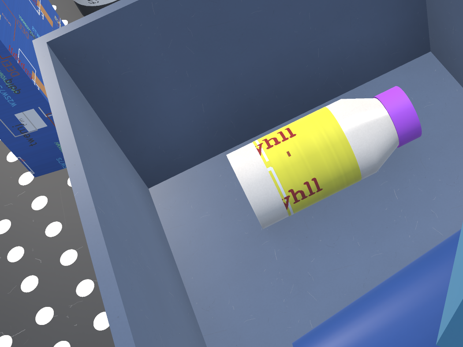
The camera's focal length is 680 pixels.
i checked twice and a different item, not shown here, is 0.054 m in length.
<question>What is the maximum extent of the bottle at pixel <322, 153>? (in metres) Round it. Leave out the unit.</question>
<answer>0.1</answer>
